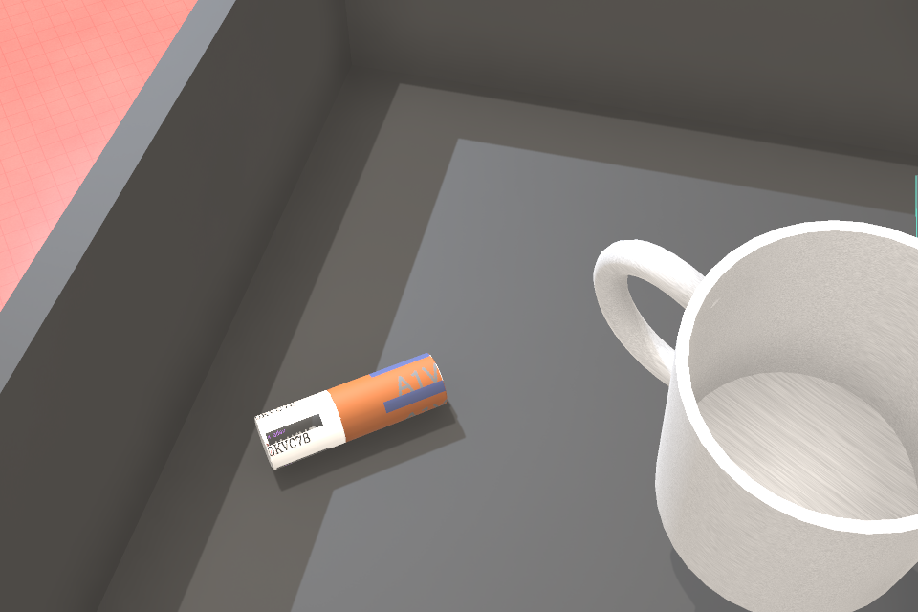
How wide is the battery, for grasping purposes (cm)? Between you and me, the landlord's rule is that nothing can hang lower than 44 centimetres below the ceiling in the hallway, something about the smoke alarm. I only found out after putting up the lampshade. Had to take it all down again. 2
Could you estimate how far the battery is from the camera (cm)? 40.2
